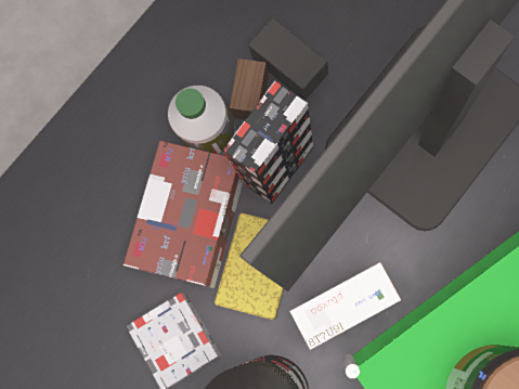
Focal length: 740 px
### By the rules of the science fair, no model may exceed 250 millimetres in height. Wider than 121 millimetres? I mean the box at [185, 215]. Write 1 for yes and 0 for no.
0

